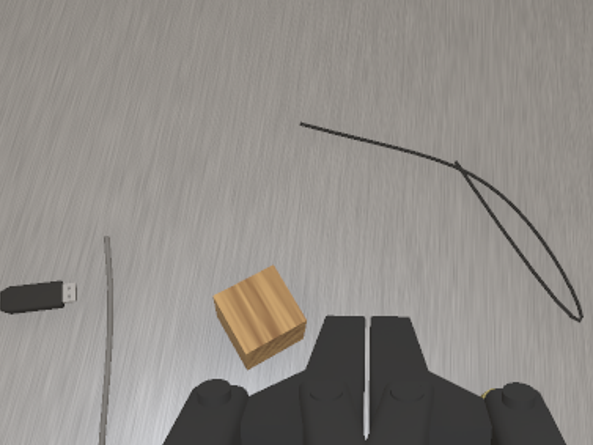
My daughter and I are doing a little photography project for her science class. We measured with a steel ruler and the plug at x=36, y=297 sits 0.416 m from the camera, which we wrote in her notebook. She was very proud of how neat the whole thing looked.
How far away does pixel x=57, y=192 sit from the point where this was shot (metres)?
Along the camera's viewing axis, pixel x=57, y=192 is 0.451 m out.
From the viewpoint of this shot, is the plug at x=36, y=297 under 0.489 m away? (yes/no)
Yes.
